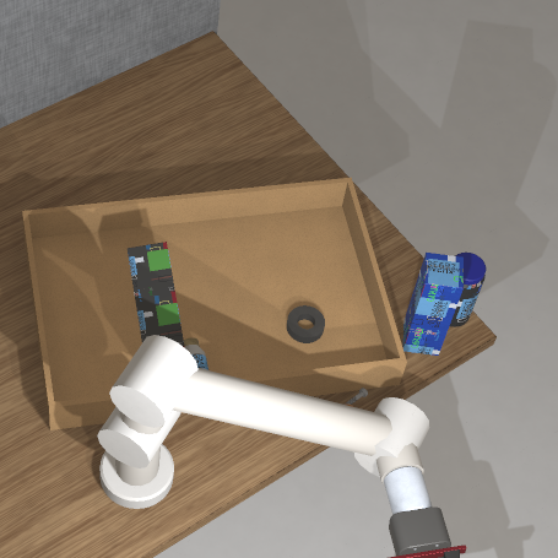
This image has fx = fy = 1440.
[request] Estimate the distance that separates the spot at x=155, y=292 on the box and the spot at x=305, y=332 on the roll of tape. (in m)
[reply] Around 0.28 metres.
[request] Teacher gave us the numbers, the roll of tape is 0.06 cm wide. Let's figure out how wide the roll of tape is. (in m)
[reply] Roughly 0.06 metres. The 0.06 cm figure must have the wrong number or unit.
